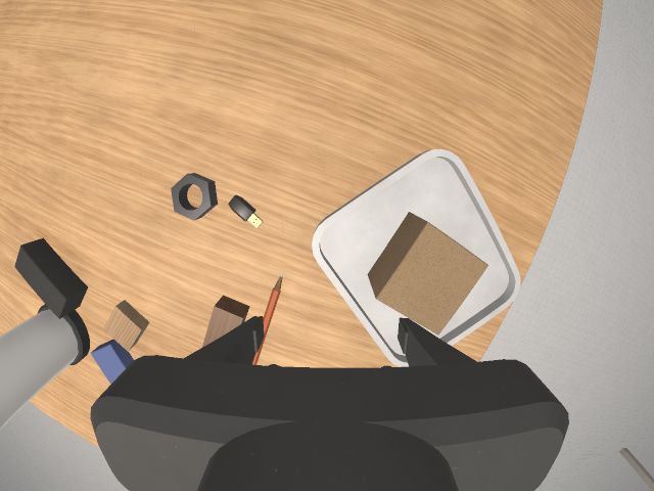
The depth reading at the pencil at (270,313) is 32.7 centimetres.
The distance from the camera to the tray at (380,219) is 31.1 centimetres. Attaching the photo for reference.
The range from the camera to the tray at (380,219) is 31.1 centimetres.
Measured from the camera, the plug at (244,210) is 30.3 centimetres away.
